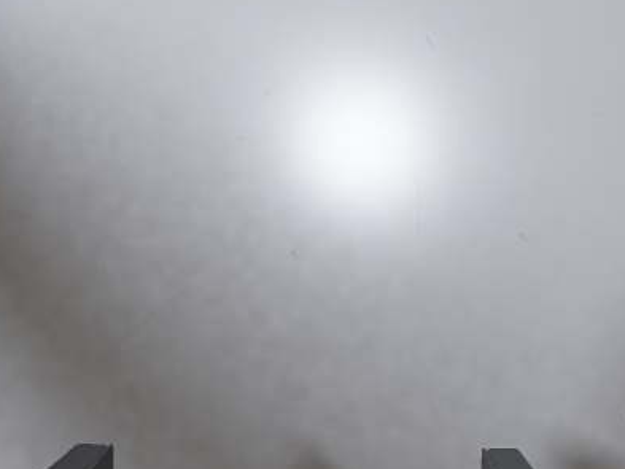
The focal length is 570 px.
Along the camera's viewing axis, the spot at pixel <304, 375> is 201 millimeters out.
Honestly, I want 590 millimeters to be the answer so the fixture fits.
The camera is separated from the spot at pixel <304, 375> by 201 millimeters.
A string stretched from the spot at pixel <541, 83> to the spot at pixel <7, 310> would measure 218 millimeters.
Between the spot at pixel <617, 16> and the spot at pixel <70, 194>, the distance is 205 millimeters.
